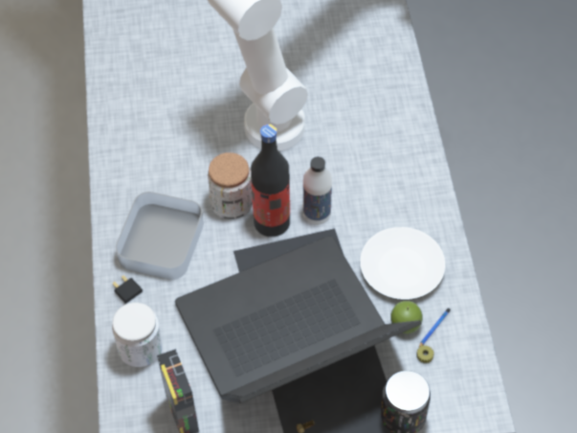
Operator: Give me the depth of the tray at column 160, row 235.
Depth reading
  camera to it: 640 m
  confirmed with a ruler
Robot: That 640 m doesn't fit this picture. I'd estimate 2.4 m.
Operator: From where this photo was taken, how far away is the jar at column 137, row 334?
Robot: 2.15 m
